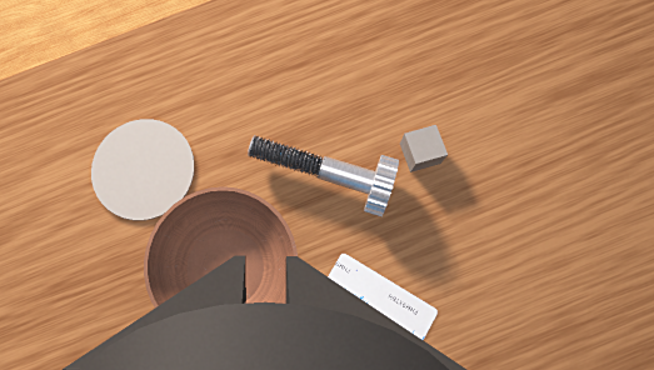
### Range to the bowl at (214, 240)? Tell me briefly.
About 505mm.

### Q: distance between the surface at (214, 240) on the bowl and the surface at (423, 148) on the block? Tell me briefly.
~187mm

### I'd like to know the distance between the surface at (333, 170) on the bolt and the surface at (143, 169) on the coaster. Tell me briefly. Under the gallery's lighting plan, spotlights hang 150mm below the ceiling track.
I'd say 166mm.

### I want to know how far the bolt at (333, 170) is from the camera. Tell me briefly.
It's about 493mm away.

